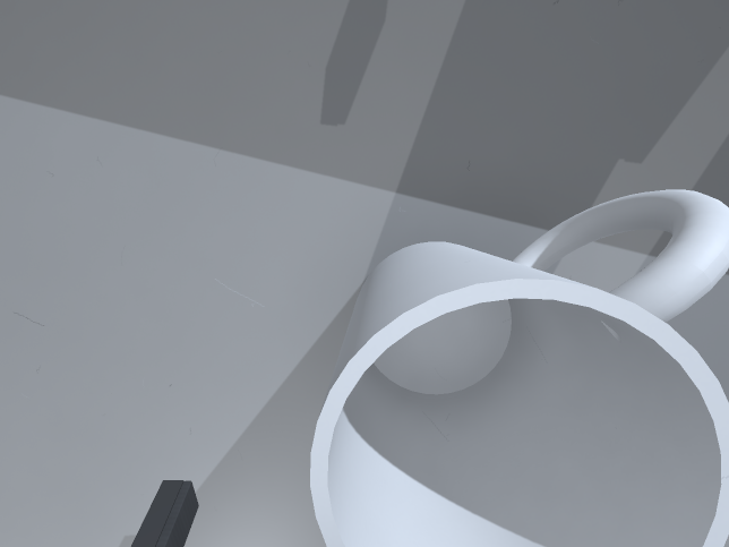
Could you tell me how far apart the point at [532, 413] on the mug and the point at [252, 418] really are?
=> 11.9 centimeters
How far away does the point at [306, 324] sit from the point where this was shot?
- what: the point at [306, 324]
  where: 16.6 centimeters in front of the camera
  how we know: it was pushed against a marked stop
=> 16.6 centimeters
